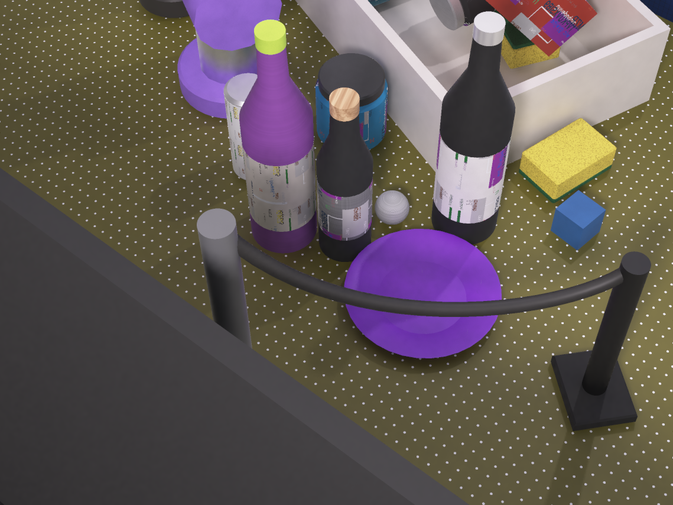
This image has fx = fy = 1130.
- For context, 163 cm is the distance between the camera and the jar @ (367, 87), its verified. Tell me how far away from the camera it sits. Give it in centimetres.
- From what you told me, 163 cm.
